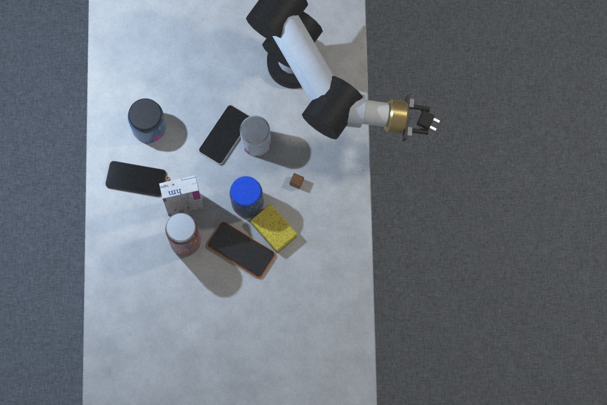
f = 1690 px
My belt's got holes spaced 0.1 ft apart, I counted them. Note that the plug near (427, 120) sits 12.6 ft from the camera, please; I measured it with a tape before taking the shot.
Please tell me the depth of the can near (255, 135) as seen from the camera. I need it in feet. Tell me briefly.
The scene depth at the can near (255, 135) is 13 ft.
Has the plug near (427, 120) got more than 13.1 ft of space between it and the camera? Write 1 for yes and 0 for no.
0
